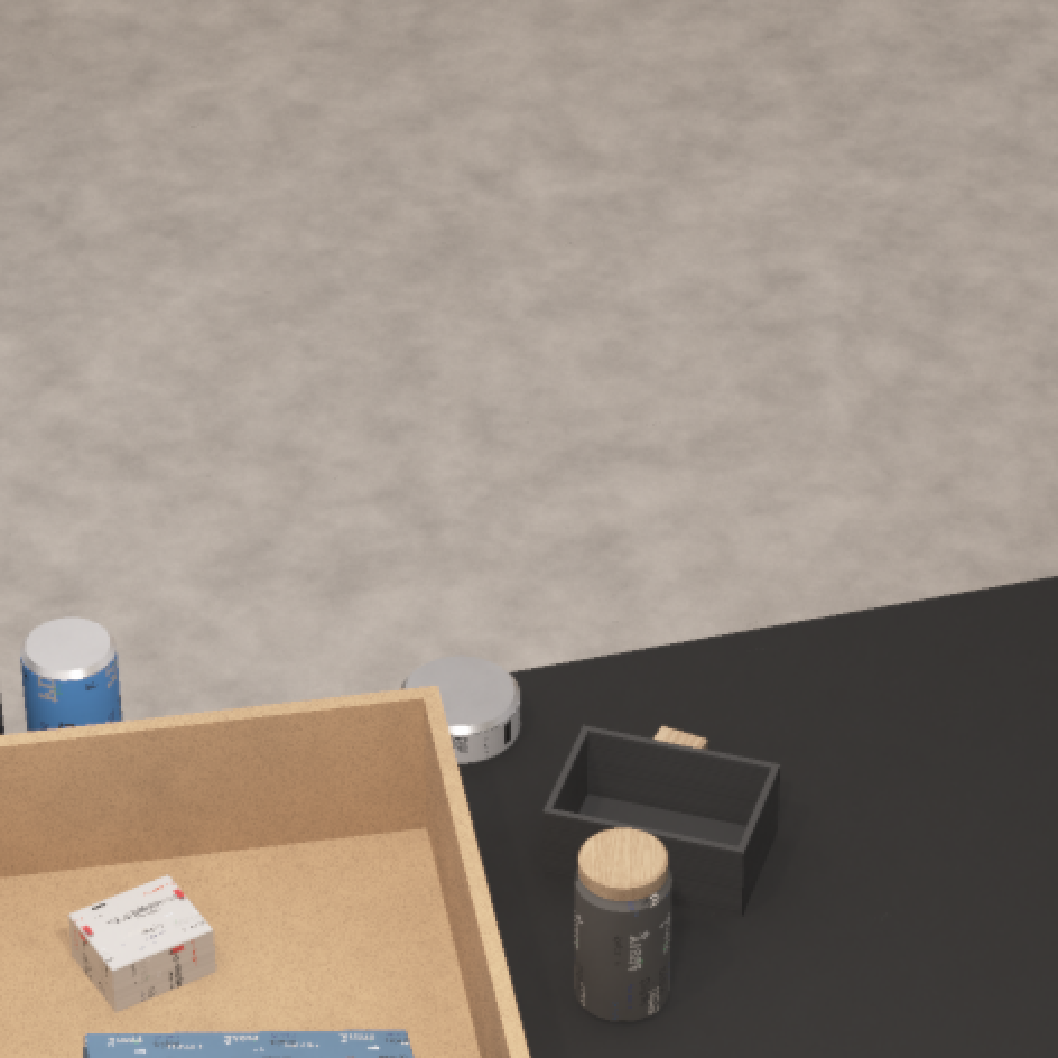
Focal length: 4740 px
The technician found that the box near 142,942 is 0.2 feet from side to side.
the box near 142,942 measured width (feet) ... 0.2
